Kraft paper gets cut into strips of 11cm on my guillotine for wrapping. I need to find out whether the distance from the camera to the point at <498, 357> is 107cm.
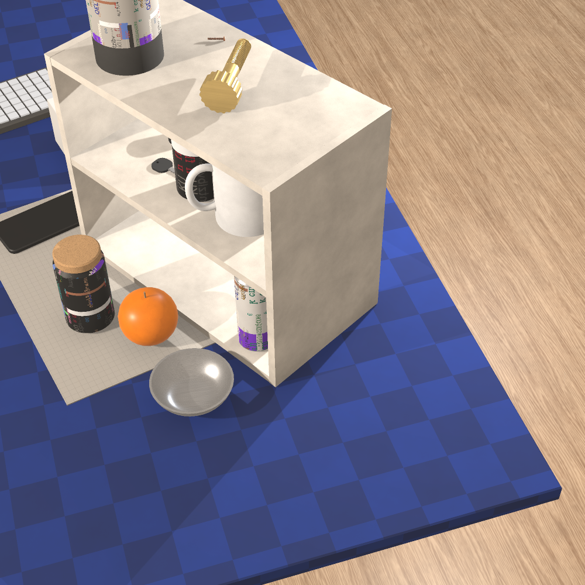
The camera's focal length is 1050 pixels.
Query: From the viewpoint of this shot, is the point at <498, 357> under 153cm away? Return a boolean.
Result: False
